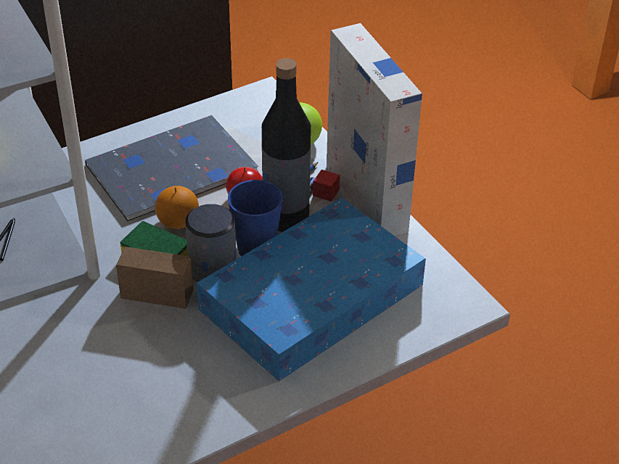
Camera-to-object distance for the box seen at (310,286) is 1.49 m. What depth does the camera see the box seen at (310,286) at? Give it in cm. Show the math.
Distance = 149.0 cm (from the question)
Answer: 149.0 cm
